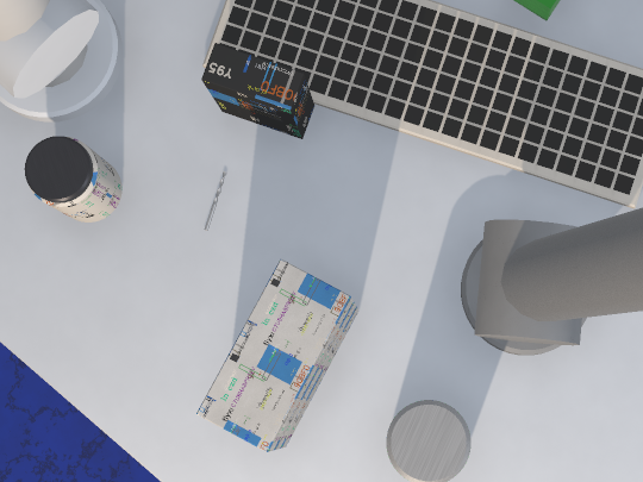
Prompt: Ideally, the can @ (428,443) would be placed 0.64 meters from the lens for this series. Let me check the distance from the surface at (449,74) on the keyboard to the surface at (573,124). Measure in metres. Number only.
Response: 0.13

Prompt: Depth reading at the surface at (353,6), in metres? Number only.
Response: 1.63

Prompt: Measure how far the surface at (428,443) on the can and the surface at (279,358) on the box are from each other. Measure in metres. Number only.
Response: 0.17

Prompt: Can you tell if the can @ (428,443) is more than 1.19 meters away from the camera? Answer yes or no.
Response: yes

